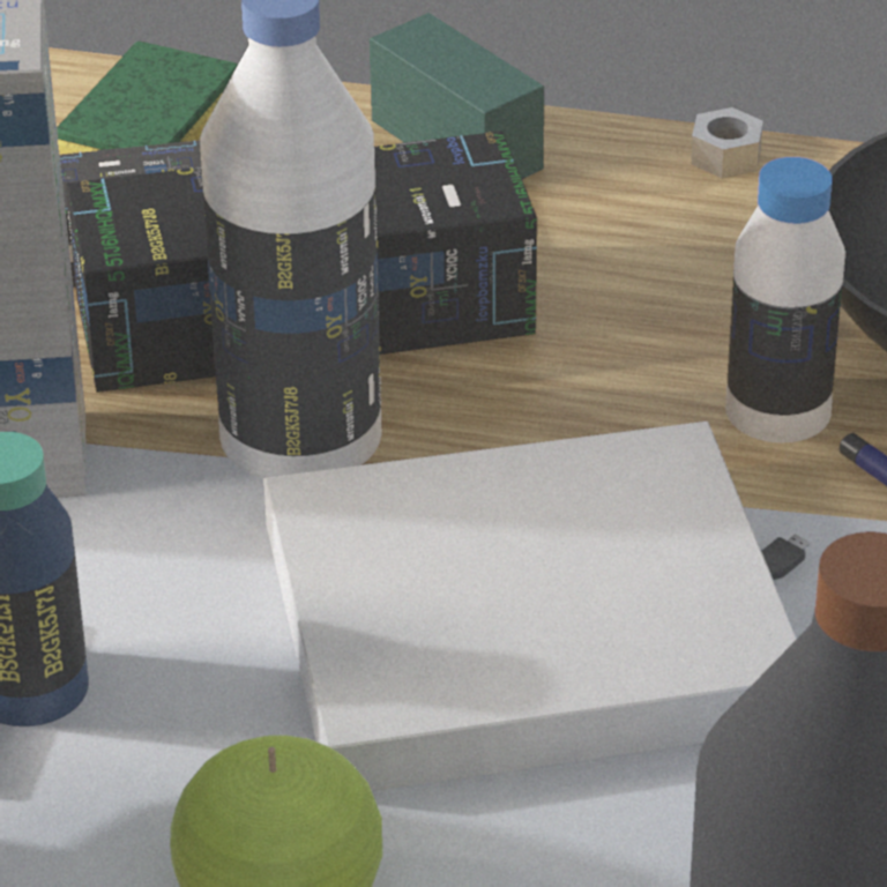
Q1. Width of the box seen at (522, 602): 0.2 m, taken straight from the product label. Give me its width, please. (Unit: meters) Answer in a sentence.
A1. Width-wise, the box seen at (522, 602) comes in at 0.2 m.

